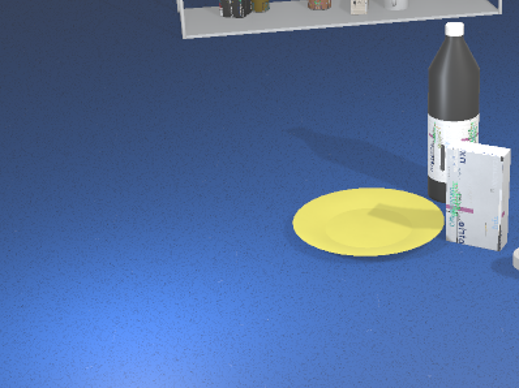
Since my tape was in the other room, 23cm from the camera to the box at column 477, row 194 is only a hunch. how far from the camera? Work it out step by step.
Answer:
Physical size ≈ 10.0 cm
Opposite edges: (446, 194), (507, 197)
Size in the image = sqrt((507 - 446)^2 + (197 - 194)^2) = 61 px
Focal length ≈ 1090 px
Depth = focal length * physical size / size in the image = 1090 * 10.0 / 61 = 178.7 cm
